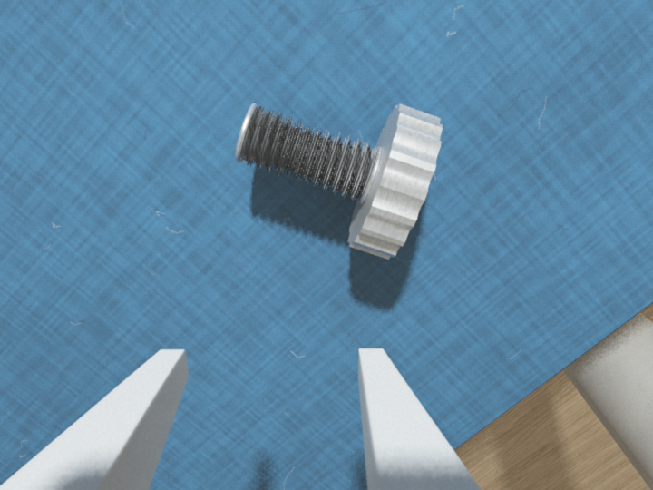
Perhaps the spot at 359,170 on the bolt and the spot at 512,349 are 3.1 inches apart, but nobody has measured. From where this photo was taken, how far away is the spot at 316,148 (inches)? 6.4 inches
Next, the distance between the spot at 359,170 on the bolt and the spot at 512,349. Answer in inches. 4.2 inches
